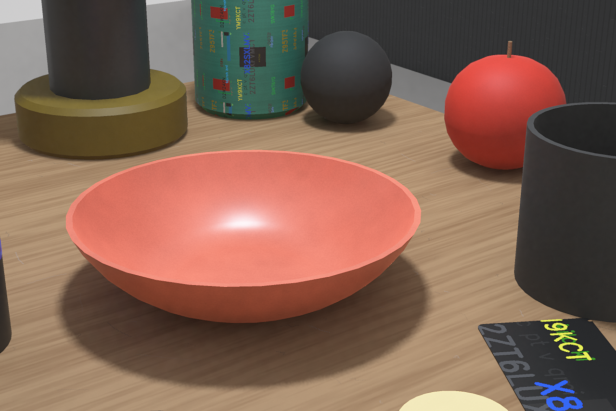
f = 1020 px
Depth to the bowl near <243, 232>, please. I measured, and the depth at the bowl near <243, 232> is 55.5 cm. 55.5 cm
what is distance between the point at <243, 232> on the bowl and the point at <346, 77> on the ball approx. 20.1 cm
